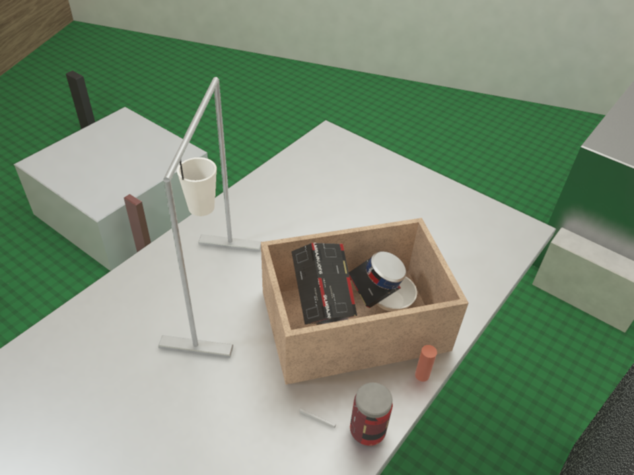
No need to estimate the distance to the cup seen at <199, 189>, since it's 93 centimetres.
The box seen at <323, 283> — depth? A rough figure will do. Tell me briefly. The box seen at <323, 283> sits 102 centimetres from the camera.
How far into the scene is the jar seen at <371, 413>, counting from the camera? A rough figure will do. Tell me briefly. The camera is separated from the jar seen at <371, 413> by 93 centimetres.
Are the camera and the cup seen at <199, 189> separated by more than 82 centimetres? yes
